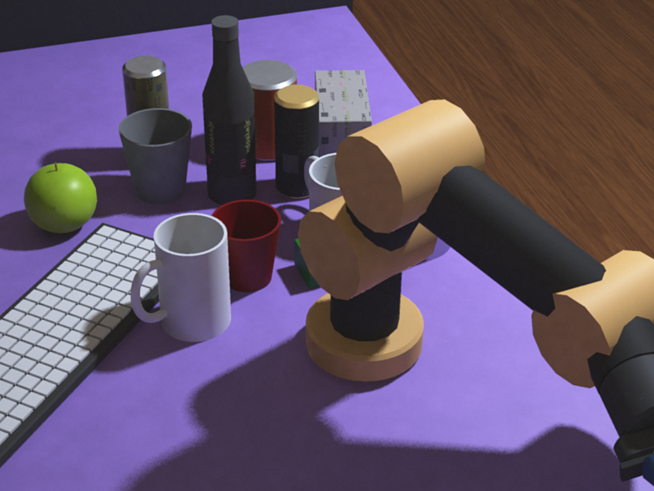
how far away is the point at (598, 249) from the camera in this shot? 102.2 inches
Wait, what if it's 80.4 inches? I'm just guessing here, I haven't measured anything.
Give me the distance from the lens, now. 102.2 inches
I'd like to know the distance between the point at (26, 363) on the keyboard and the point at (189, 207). 13.1 inches
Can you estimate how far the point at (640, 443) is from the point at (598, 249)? 61.4 inches
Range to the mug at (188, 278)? 51.4 inches
